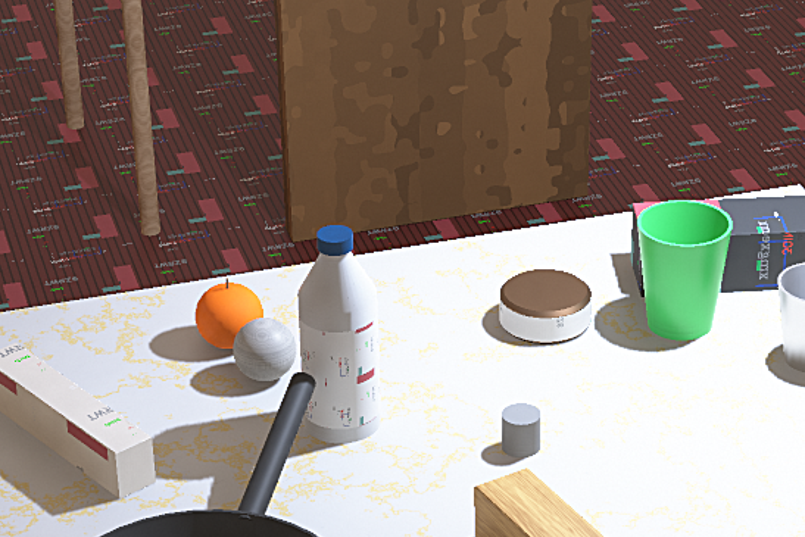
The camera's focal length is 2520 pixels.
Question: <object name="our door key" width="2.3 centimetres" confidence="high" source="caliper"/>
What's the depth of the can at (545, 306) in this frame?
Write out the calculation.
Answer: Actual size ≈ 8.3 cm
Edge pixels: (499, 306), (590, 306)
Size in pixels = 590 - 499 = 91 px
Distance = focal length · actual size / size in pixels = 2520 · 8.3 / 91 = 229.8 cm
